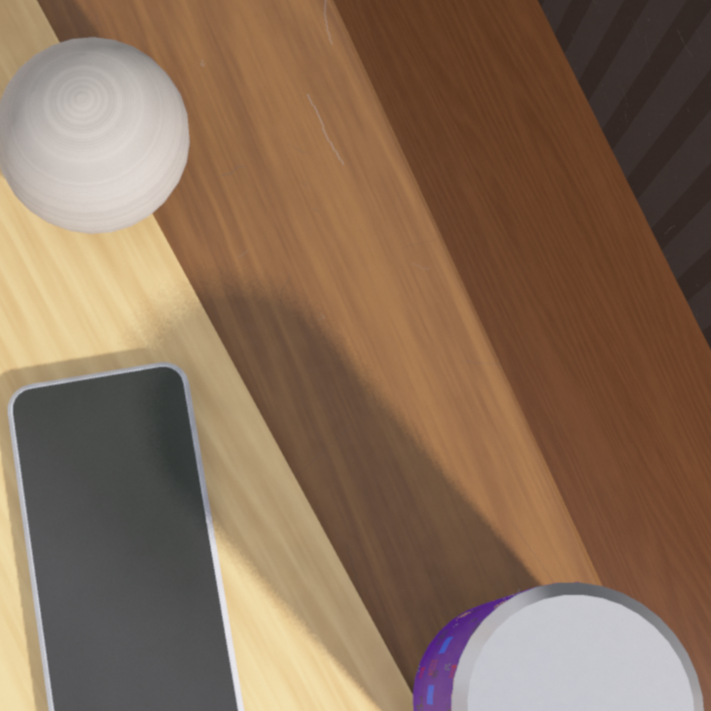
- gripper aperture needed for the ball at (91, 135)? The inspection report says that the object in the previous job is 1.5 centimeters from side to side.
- In reality, the ball at (91, 135) is 7 centimeters wide.
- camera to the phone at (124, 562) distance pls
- The phone at (124, 562) has a depth from the camera of 54.1 centimeters.
